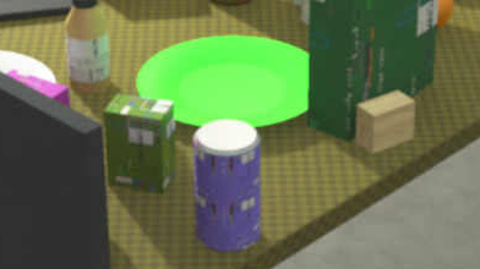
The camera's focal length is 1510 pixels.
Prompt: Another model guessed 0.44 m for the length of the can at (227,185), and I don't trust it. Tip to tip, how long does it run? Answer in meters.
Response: 0.13 m

